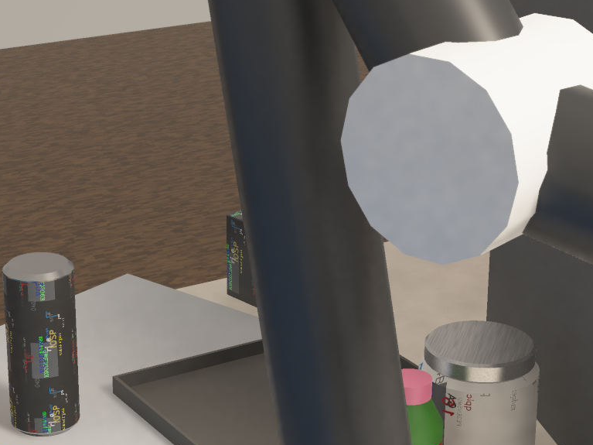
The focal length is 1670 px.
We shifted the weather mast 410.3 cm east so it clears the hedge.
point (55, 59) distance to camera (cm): 593.9
